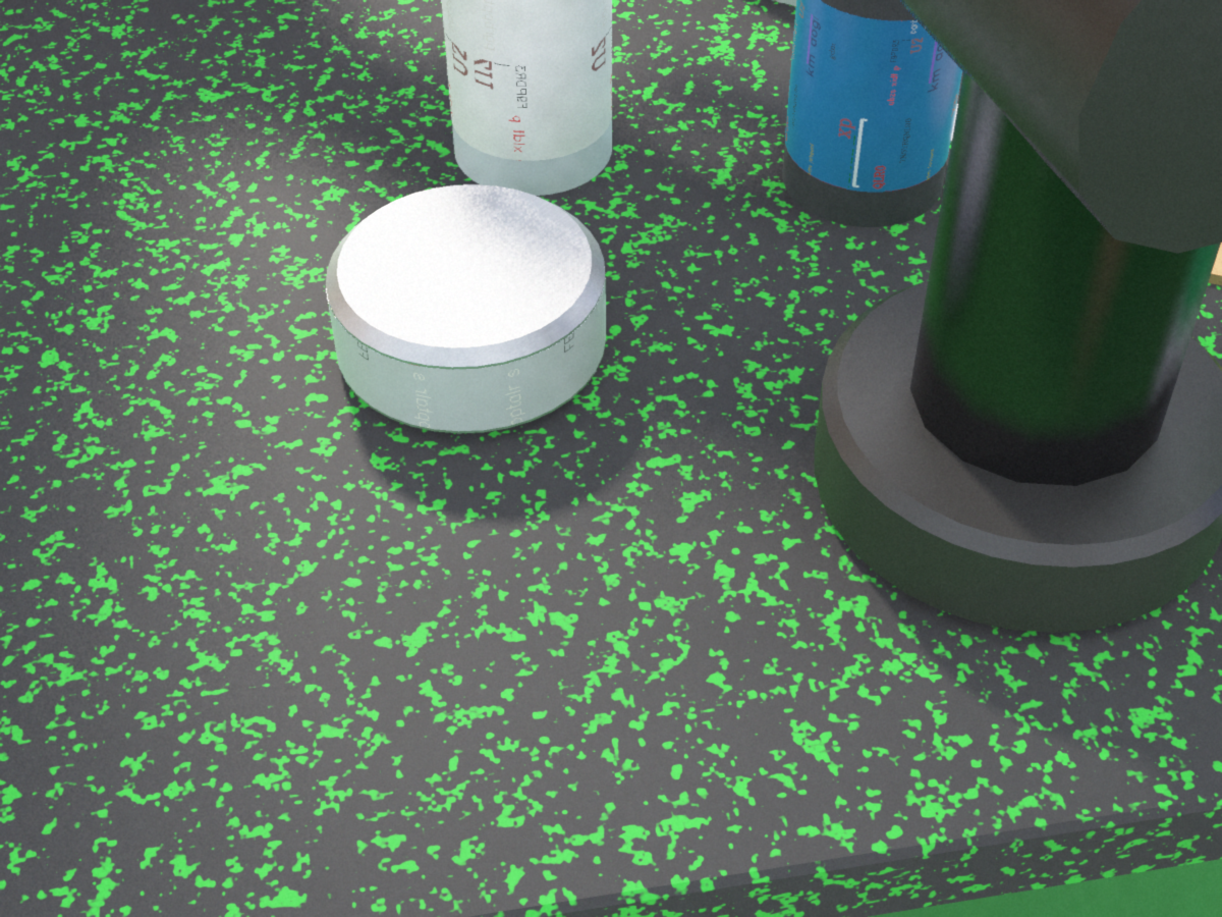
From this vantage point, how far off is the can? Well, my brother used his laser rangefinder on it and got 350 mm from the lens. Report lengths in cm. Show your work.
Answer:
Distance from the camera ≈ 35.0 cm (from the question)
There's nothing to calculate: the depth is 35.0 cm.
